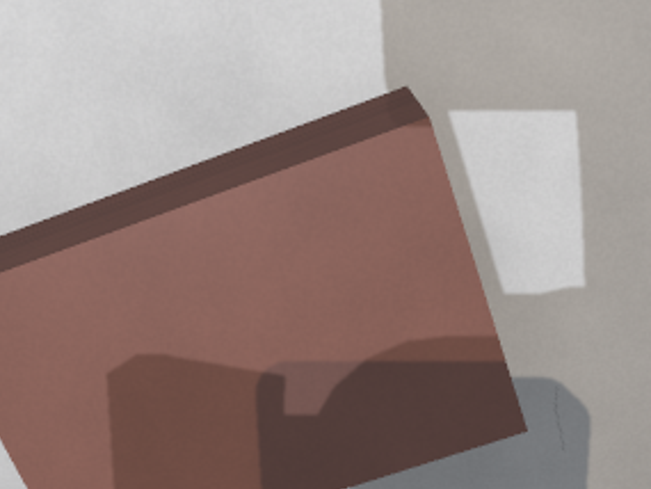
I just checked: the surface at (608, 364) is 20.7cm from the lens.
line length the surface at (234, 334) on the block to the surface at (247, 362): 0.6cm
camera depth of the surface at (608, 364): 20.7cm
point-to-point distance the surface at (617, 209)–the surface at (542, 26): 3.9cm
